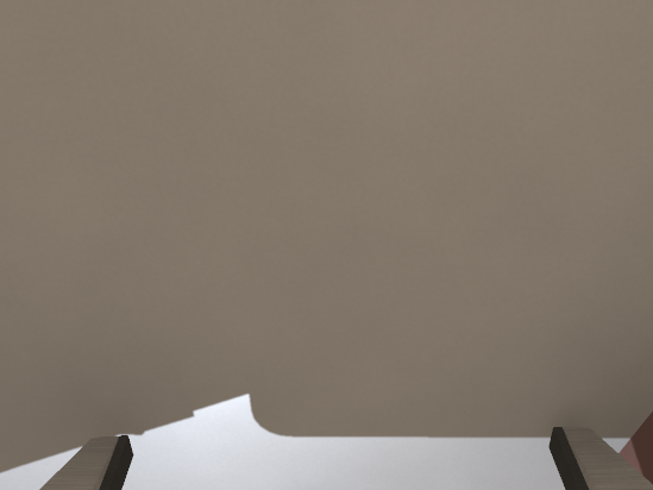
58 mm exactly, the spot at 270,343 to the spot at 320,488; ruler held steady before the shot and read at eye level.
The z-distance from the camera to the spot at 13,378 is 164 mm.
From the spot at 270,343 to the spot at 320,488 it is 58 mm.
